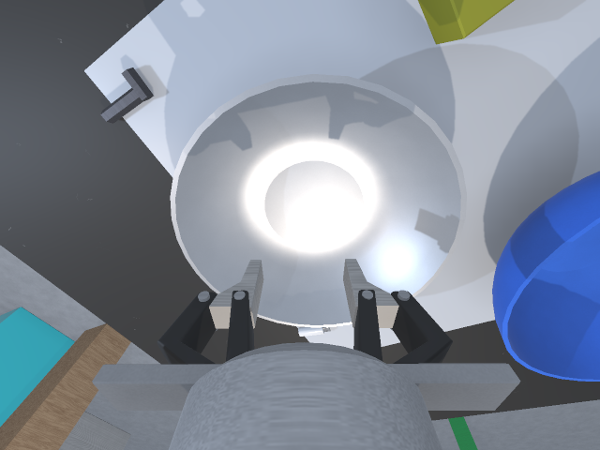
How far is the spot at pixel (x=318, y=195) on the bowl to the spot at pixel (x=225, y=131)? 3 inches or so.
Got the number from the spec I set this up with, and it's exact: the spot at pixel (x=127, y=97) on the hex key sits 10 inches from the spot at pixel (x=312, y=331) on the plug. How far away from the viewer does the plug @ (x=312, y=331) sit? 10 inches from the camera.
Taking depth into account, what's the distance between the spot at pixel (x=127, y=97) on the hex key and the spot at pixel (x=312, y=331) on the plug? You said it's 10 inches.
